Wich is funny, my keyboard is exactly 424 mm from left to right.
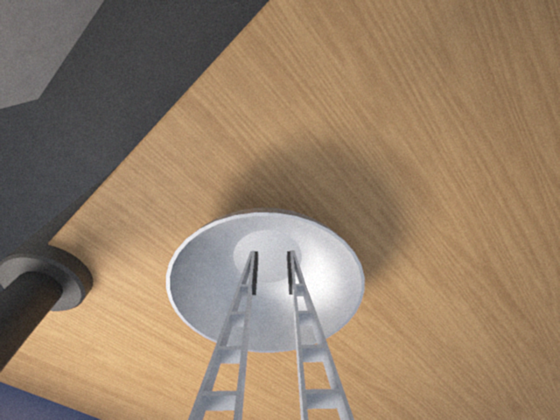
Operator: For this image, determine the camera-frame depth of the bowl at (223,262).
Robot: In camera coordinates, the bowl at (223,262) has a depth of 317 mm.
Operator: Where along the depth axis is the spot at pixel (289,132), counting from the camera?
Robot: The distance between the lens and the spot at pixel (289,132) is 247 mm.
